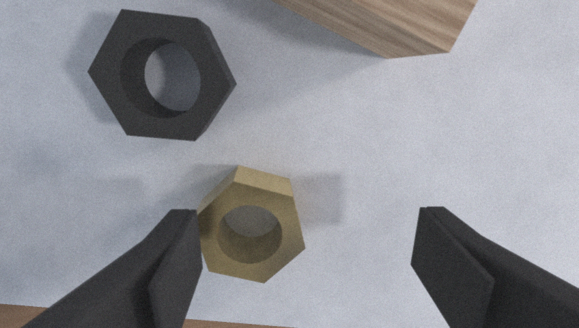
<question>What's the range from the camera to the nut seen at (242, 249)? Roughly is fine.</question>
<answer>roughly 0.13 m</answer>
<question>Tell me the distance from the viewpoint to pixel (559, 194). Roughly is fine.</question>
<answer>roughly 0.14 m</answer>
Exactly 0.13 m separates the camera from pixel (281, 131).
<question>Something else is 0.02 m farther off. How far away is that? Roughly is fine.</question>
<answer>0.15 m</answer>
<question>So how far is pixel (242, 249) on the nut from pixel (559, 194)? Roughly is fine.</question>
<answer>roughly 0.15 m</answer>
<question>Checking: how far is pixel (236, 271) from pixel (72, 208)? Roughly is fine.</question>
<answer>roughly 0.08 m</answer>
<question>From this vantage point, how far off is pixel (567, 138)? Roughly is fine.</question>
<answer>roughly 0.14 m</answer>
